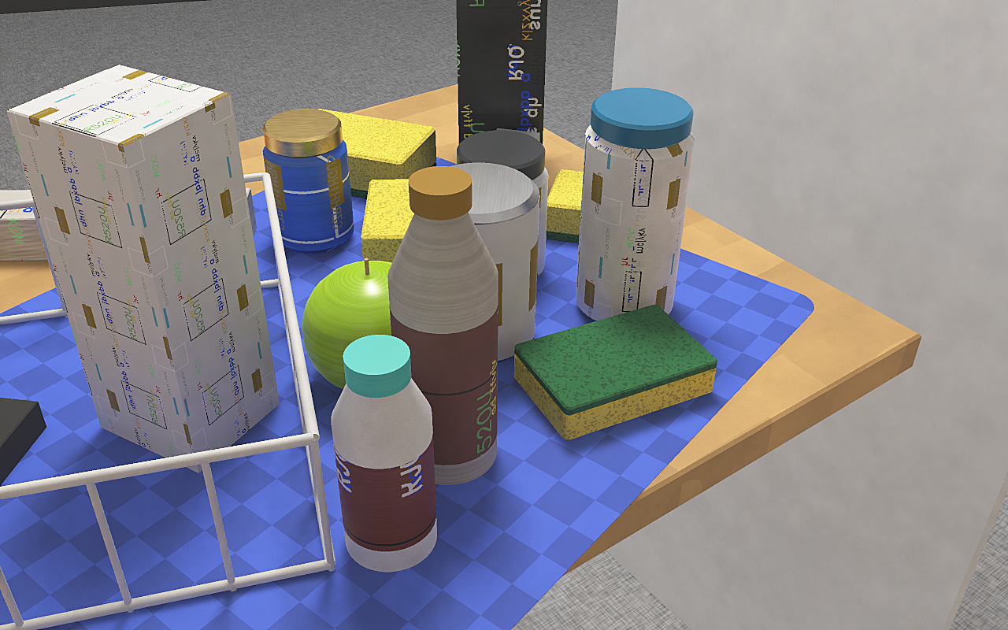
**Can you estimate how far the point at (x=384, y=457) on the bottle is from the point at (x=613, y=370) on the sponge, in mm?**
184

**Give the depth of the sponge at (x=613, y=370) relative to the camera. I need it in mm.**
586

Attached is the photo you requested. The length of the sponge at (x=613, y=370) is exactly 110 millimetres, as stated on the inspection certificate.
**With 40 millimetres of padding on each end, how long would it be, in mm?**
190

